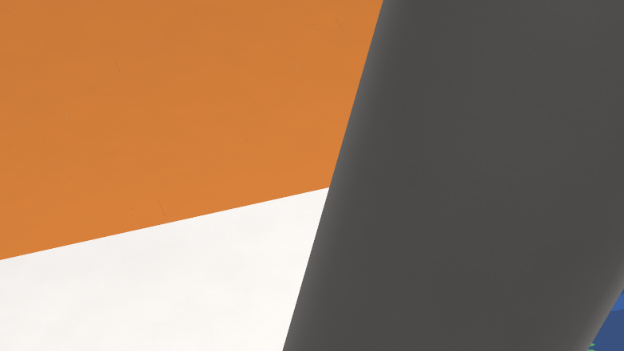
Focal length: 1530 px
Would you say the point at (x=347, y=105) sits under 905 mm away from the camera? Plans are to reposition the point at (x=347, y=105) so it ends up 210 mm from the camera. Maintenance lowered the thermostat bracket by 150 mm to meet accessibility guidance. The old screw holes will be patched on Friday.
nope
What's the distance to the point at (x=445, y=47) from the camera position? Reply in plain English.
250 mm, roughly.
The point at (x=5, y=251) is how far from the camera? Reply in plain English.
About 1723 mm from the camera.
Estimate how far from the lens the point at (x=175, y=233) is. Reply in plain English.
Approximately 776 mm.
